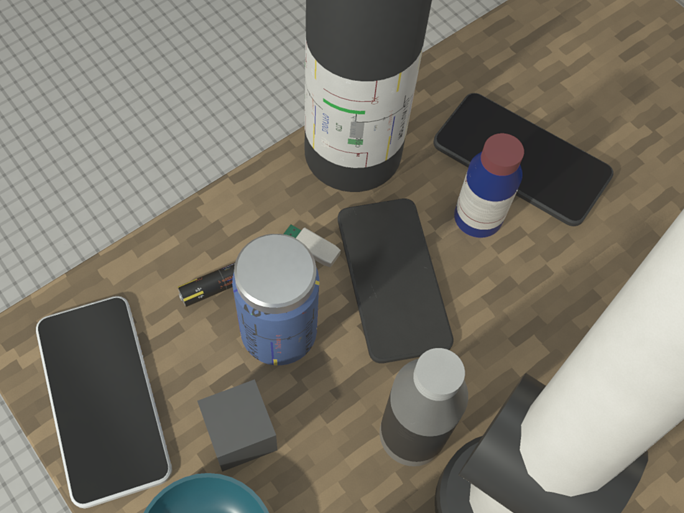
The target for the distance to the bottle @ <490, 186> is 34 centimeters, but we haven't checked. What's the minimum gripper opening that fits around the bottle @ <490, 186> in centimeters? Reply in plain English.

Just about 4cm.

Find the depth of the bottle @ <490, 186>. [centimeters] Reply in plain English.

I'd say 66.8cm.

